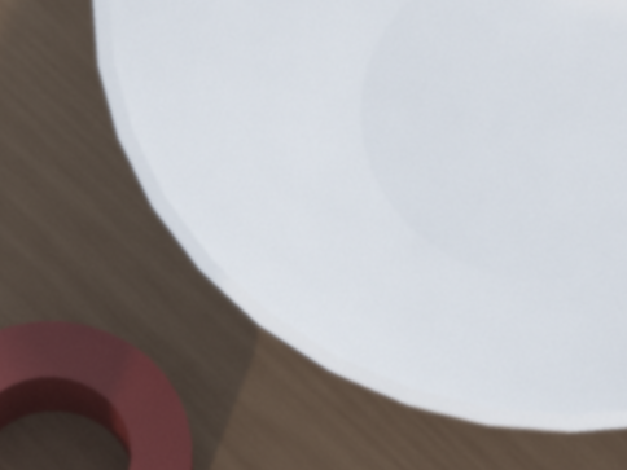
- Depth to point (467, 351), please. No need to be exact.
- 76 centimetres
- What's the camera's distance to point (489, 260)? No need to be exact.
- 78 centimetres
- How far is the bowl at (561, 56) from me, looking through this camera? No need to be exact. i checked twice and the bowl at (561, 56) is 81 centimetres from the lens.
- 81 centimetres
